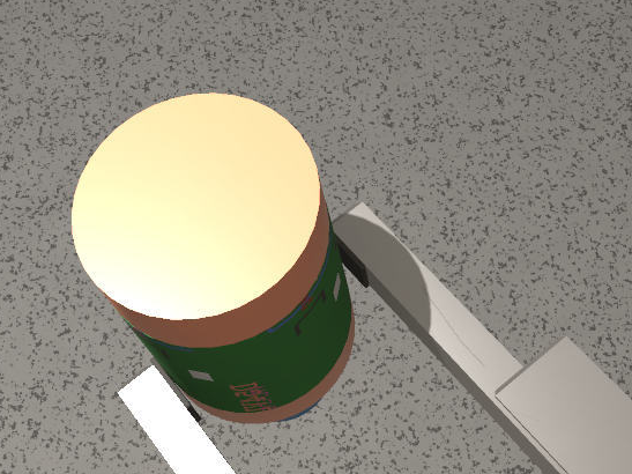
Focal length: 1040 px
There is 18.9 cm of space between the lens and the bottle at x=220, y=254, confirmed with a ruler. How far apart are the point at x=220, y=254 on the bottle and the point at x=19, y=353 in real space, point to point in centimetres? 110.8 cm
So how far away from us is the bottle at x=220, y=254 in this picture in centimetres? 18.9 cm
